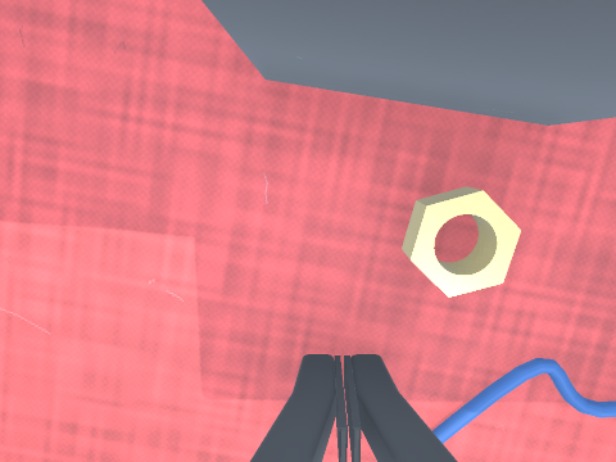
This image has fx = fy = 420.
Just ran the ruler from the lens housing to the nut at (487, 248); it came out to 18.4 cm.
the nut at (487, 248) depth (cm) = 18.4
